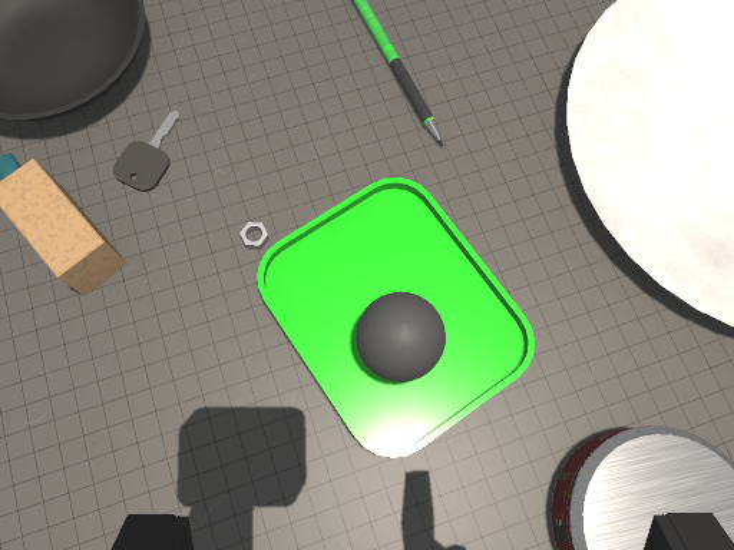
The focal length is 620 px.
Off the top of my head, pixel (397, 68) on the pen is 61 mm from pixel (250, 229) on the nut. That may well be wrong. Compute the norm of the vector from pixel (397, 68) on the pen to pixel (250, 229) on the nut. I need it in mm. 129 mm
